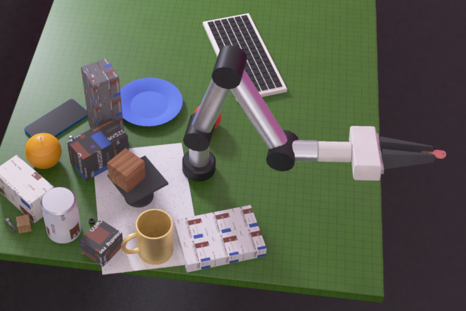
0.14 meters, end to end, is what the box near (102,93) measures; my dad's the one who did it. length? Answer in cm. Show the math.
Physical size = 14.0 cm (as stated)
There's nothing to calculate: the length is 14.0 cm.
